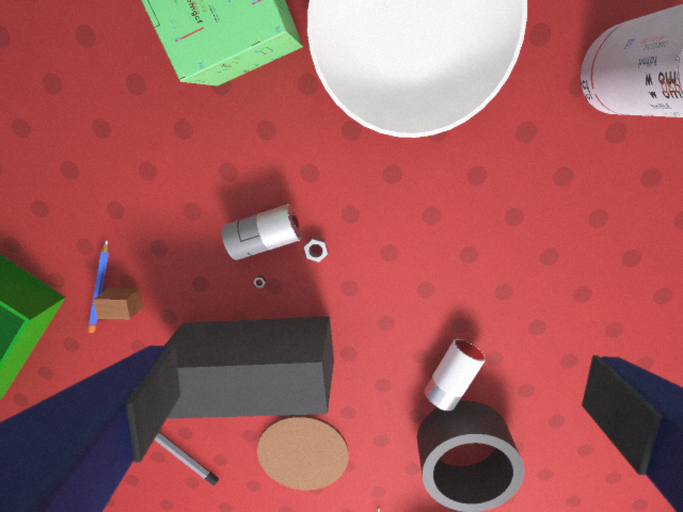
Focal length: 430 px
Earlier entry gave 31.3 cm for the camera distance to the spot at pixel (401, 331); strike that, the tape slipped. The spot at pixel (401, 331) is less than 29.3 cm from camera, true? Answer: No
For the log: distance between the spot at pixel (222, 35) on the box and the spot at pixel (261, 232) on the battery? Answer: 14.9 cm
